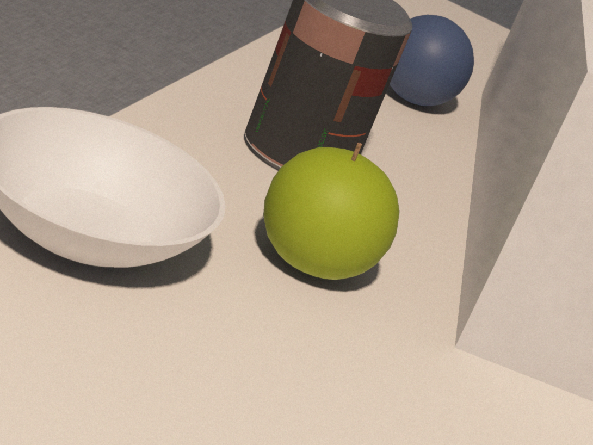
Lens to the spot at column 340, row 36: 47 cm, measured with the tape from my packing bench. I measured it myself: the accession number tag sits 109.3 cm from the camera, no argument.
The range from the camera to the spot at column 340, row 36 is 47 cm.
